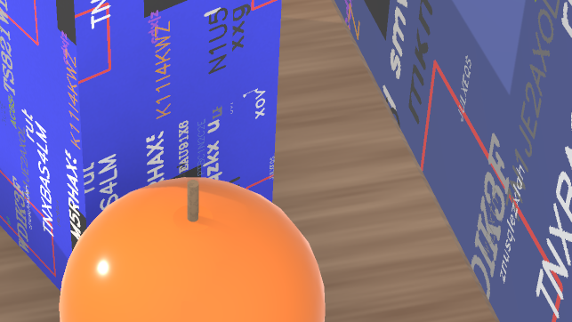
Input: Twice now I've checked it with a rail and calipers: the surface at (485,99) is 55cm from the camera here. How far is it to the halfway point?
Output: 27.5cm.
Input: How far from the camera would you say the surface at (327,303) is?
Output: 42.6cm.
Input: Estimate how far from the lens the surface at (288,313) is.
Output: 36.2cm.
